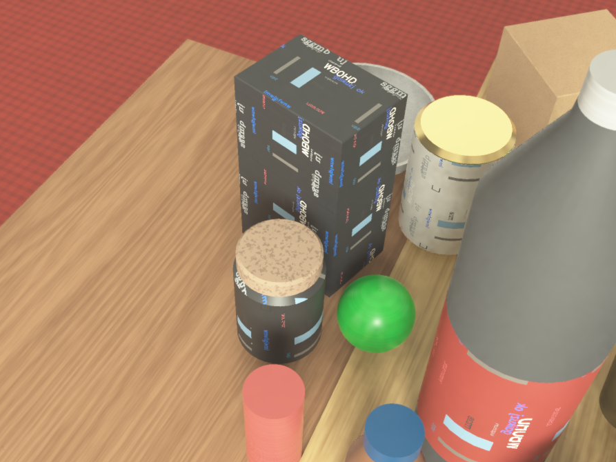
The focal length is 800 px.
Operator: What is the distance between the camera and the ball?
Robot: ~0.553m
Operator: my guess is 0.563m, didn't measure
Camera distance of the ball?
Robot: ~0.553m
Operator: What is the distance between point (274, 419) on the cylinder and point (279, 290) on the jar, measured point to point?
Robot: ~0.089m
